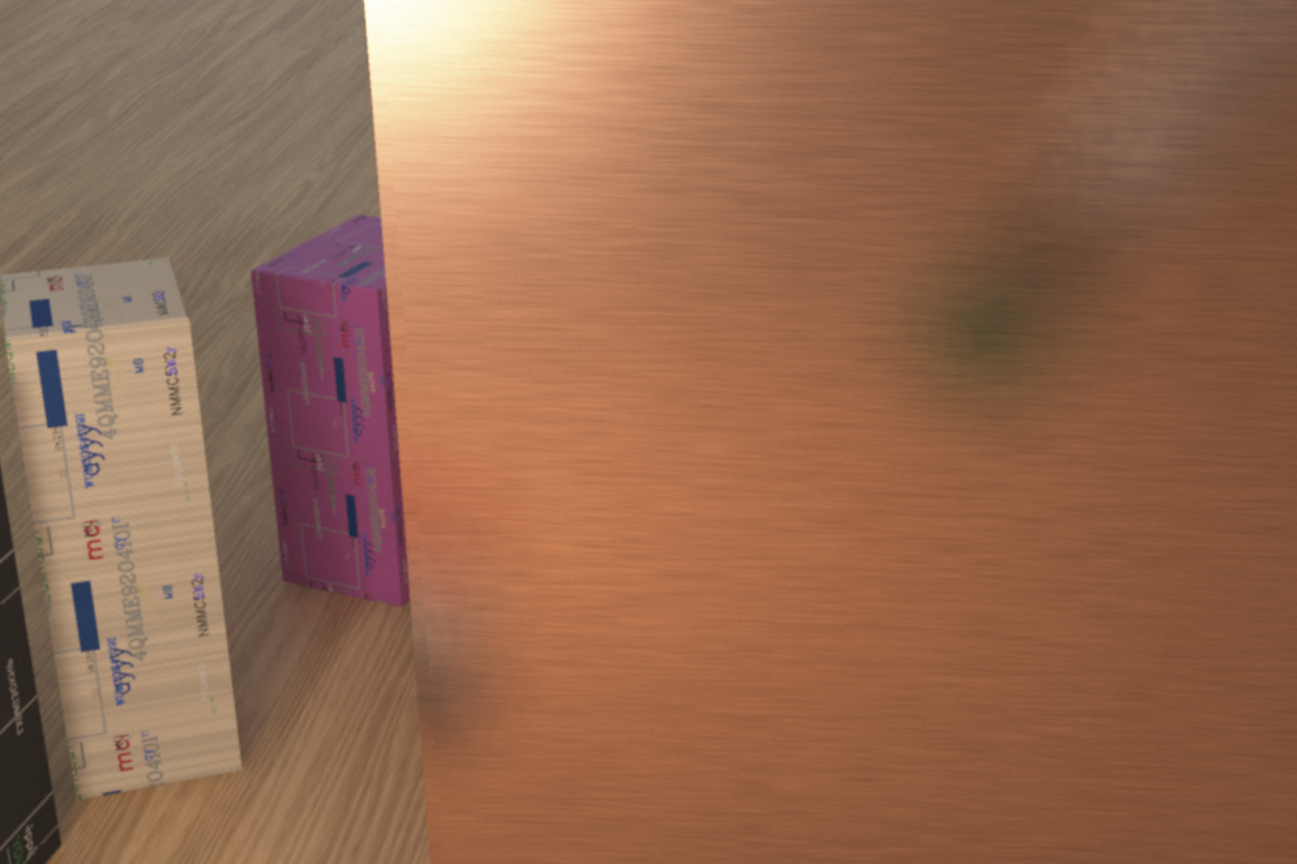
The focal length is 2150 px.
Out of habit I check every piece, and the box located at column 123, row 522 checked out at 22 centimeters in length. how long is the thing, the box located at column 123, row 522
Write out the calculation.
True size = 22.0 cm (your figure)
Answer: 22.0 cm
